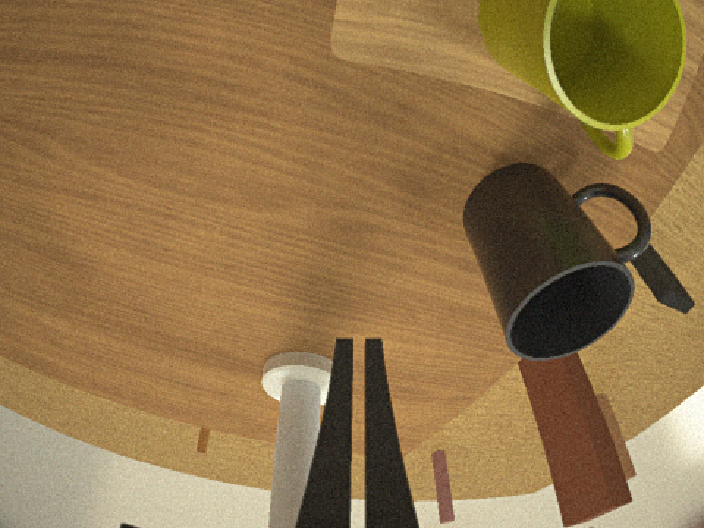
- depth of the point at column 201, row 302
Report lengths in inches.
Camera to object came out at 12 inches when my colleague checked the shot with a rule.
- 12 inches
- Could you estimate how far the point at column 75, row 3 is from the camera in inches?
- 5.6 inches
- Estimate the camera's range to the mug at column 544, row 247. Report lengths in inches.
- 6.5 inches
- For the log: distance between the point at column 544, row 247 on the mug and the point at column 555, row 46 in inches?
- 4.6 inches
